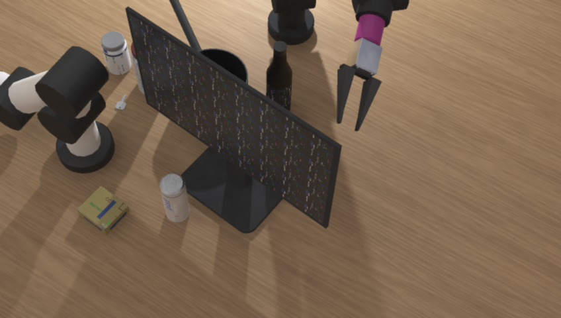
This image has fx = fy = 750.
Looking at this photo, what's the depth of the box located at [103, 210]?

It's 1.64 m away.

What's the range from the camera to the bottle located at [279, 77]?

The bottle located at [279, 77] sits about 1.69 m away.

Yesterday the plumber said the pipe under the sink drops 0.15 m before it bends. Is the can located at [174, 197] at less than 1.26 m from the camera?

no

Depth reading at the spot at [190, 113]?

That's 1.58 m.

